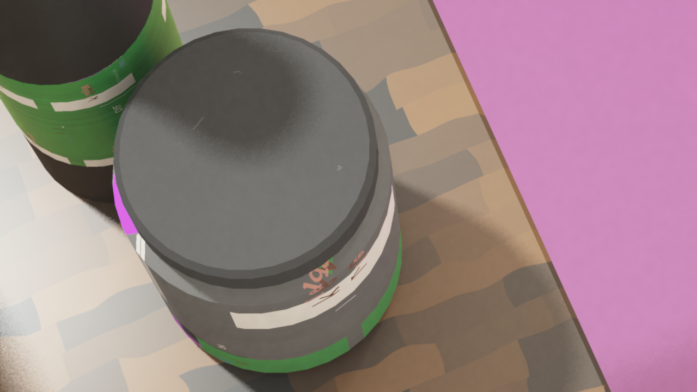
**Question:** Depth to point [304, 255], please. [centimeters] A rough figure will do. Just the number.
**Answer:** 59

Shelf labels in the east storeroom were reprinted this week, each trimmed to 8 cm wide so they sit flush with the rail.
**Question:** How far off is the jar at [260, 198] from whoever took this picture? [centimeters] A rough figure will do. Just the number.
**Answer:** 59

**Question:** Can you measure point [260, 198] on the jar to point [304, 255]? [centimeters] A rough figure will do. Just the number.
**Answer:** 2

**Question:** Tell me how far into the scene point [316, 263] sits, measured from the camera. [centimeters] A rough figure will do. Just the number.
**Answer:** 60

